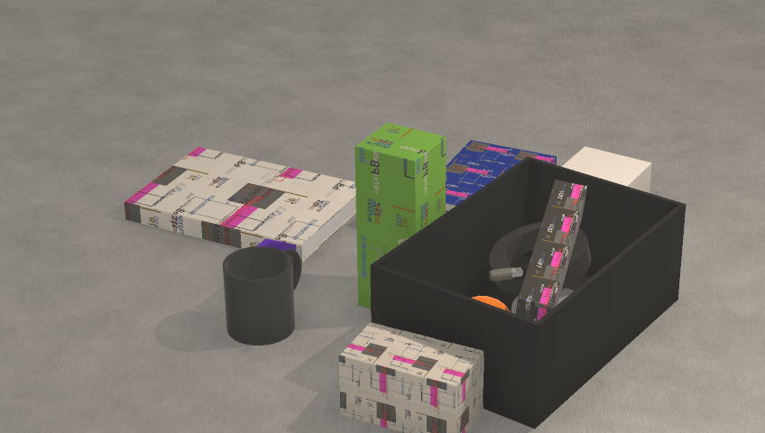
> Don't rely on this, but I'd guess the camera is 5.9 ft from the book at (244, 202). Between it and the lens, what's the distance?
~6.7 ft.
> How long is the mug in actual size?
~0.4 ft.
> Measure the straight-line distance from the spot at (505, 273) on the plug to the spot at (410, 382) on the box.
~0.7 ft.
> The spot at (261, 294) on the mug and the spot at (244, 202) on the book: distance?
~0.9 ft.
